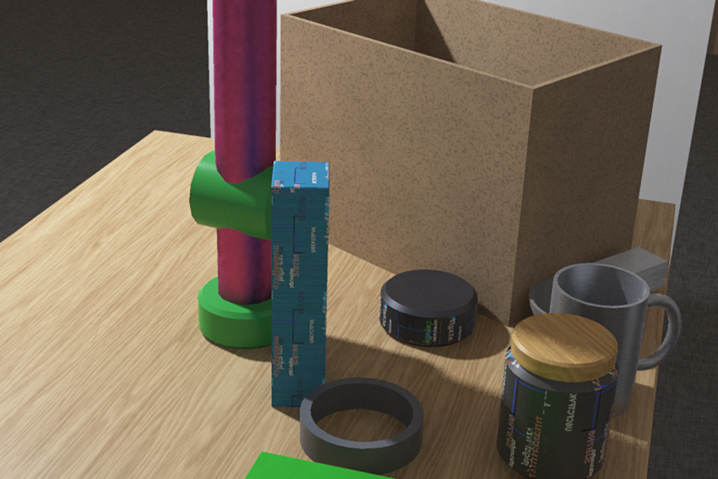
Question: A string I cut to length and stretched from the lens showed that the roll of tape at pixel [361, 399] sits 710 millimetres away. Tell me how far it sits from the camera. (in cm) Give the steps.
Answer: Distance from the camera = 71.0 cm (from the question)
So the depth is 71.0 cm.
